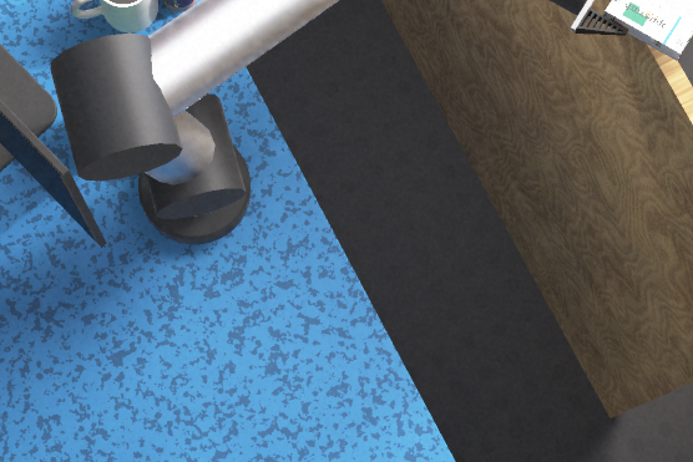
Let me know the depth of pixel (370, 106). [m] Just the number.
2.81
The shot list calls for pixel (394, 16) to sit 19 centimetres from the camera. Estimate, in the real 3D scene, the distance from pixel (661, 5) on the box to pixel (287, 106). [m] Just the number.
1.17
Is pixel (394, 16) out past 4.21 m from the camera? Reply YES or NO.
NO
